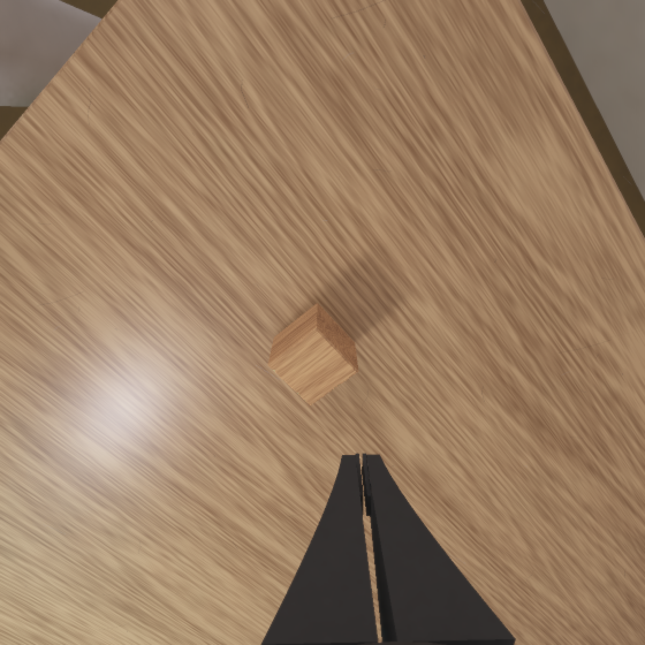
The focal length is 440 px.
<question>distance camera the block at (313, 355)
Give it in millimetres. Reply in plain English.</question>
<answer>It's roughly 246 millimetres from the lens.</answer>
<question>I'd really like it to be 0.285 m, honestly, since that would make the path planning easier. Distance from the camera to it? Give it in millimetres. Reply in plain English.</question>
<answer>That's 246 millimetres.</answer>
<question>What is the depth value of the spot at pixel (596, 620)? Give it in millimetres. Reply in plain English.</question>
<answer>404 millimetres, roughly.</answer>
